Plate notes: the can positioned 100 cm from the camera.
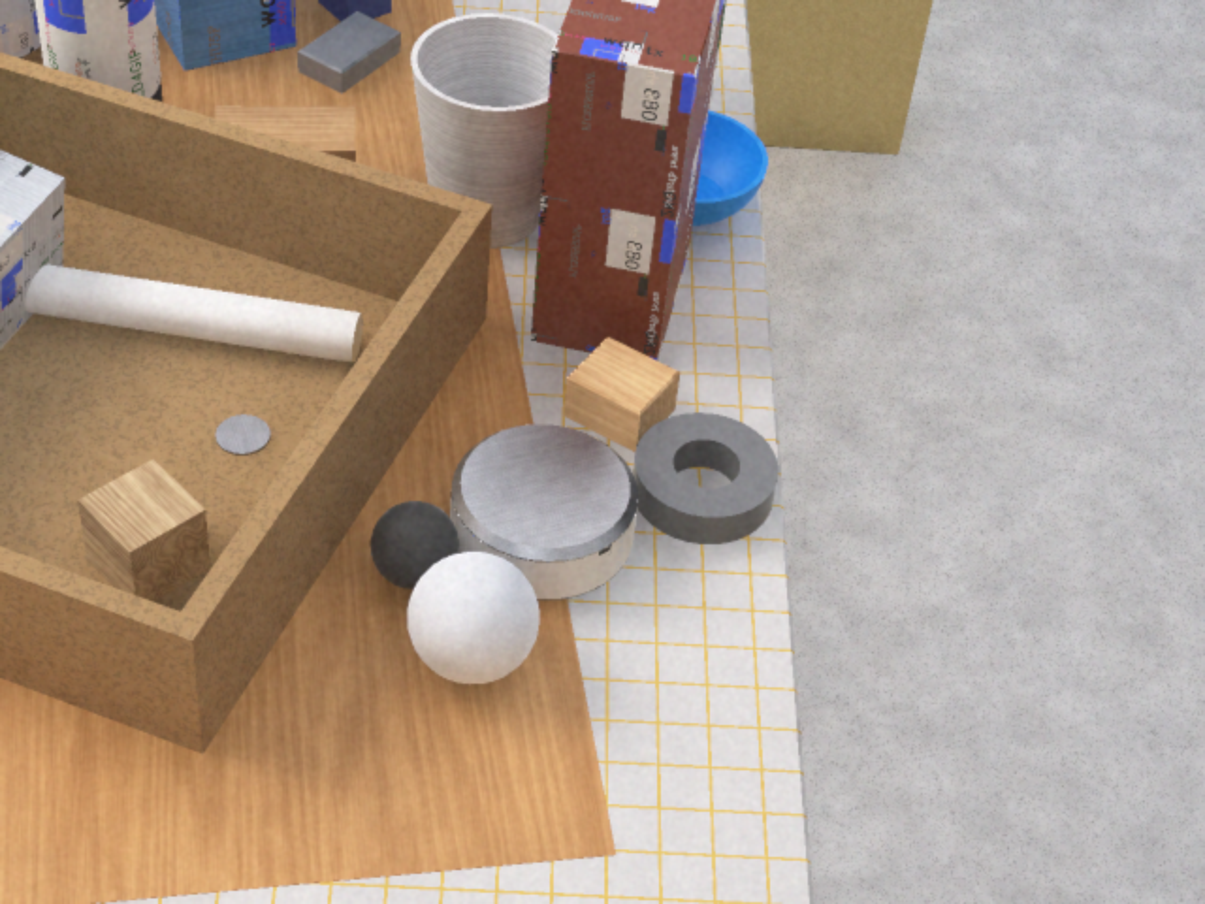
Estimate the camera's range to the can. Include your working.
Depth ≈ 100.0 cm (given)
Answer: 100.0 cm
